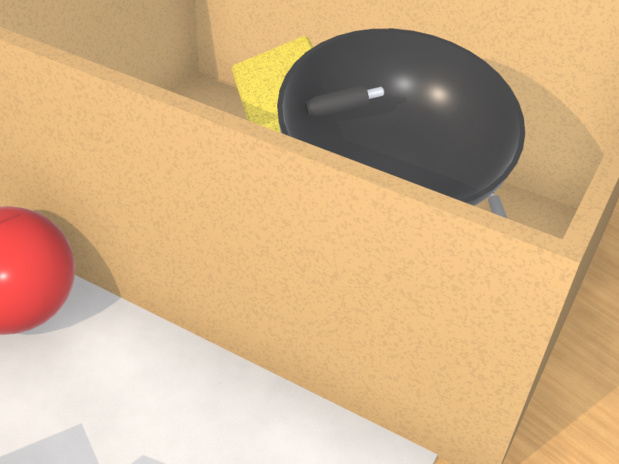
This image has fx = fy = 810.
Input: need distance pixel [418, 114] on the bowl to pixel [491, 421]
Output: Taking depth into account, pixel [418, 114] on the bowl and pixel [491, 421] are 7.8 inches apart.
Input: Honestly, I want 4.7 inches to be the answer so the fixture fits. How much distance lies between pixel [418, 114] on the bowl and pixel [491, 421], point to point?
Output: The 3D distance between pixel [418, 114] on the bowl and pixel [491, 421] comes to 7.8 inches.
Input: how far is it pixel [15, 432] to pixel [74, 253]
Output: Taking depth into account, pixel [15, 432] and pixel [74, 253] are 4.8 inches apart.
